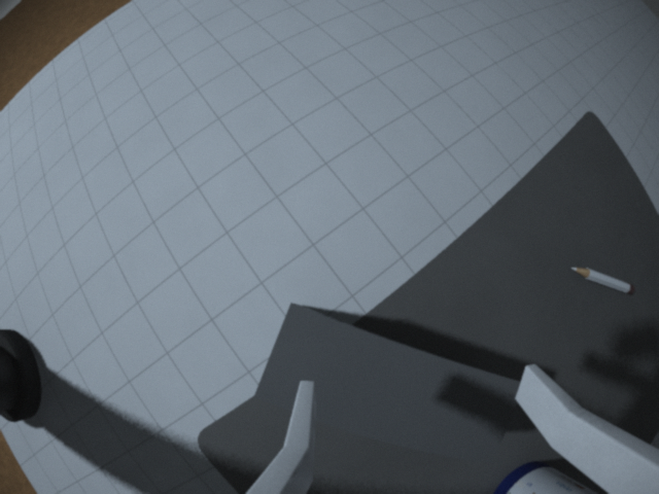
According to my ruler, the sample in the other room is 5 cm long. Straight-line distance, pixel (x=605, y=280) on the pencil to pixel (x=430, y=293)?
17.9 cm
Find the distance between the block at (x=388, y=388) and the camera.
14.5 cm
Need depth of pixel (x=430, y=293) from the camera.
21.6 cm
